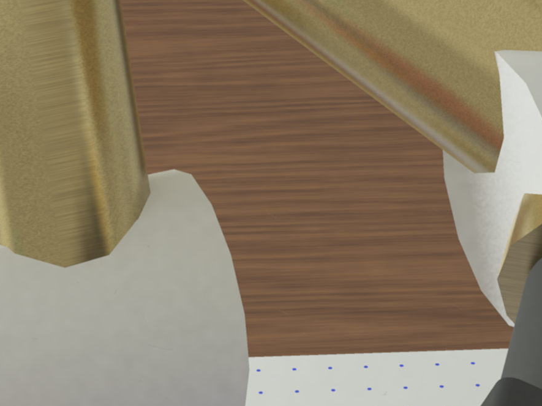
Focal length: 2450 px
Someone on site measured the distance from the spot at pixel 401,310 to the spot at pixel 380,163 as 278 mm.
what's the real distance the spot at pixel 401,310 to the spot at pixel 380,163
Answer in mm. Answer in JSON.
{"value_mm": 278}
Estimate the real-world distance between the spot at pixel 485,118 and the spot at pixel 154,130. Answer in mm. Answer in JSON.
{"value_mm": 1944}
